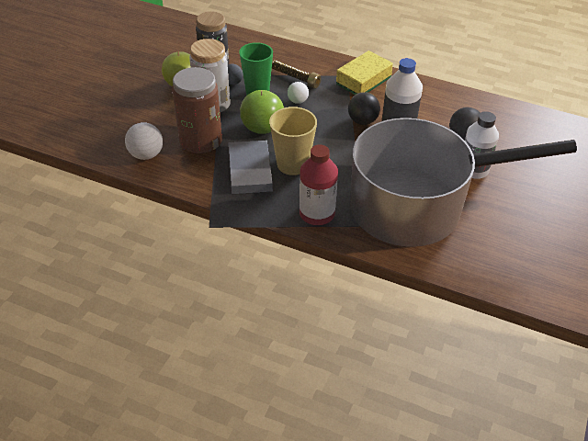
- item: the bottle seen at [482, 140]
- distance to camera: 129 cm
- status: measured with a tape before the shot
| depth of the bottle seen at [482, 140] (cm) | 129 |
